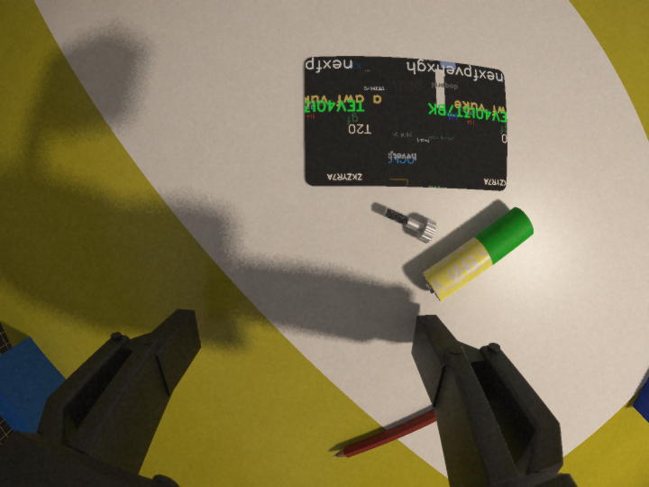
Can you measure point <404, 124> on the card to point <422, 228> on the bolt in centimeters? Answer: 4.2 cm.
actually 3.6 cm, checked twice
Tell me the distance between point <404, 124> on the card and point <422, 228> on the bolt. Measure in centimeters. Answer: 3.6 cm.
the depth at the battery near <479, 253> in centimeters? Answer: 9.5 cm.
